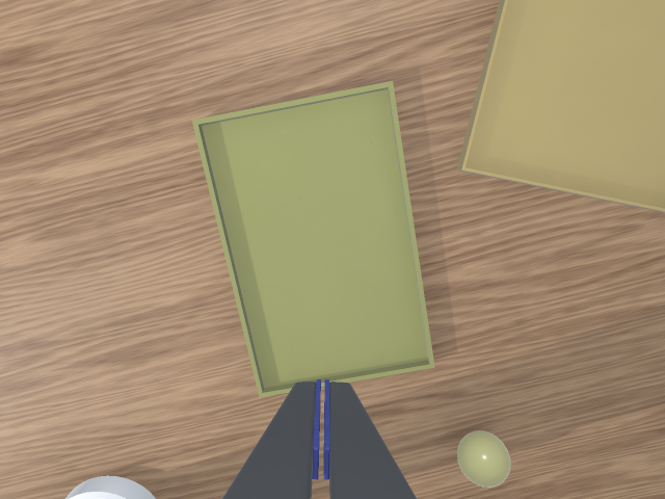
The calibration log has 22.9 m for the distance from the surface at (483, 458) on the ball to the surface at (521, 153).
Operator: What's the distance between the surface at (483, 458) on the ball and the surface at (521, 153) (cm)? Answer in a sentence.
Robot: I think there's been a mix-up: it looks like 22.9cm, not 22.9 m.
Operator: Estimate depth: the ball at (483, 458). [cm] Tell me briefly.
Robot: About 29.4cm from the camera.
